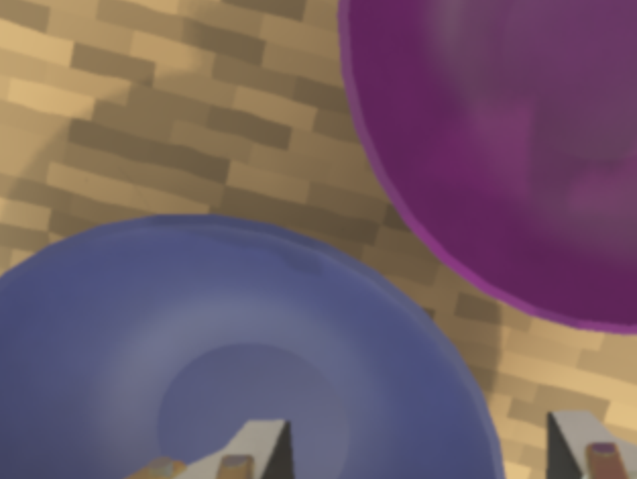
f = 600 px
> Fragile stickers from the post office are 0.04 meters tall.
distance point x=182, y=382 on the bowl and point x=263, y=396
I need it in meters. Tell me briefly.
Just about 0.031 meters.
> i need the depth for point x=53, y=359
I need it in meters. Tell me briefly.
I'd estimate 0.22 meters.
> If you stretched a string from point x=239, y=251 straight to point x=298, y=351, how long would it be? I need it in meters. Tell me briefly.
Estimated: 0.049 meters.
